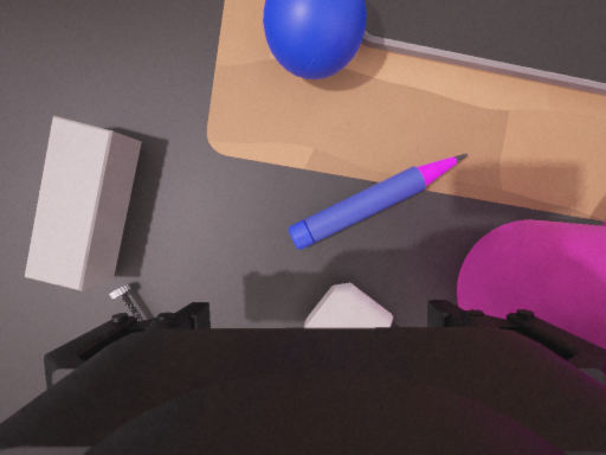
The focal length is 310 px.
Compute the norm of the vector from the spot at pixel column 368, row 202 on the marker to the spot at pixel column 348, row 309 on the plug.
Around 5.3 centimetres.
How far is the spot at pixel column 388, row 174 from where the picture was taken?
Around 15.6 centimetres.
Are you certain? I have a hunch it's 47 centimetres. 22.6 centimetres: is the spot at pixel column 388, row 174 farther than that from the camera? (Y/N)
N.
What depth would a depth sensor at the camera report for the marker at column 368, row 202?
Around 14.5 centimetres.
